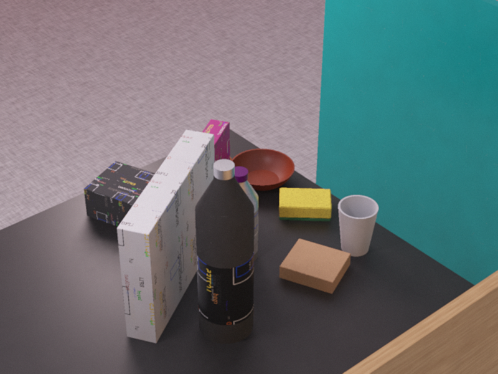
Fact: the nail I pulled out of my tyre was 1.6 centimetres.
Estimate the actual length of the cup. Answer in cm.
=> It's about 10 centimetres long.
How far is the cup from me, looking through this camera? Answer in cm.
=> It's about 168 centimetres away.
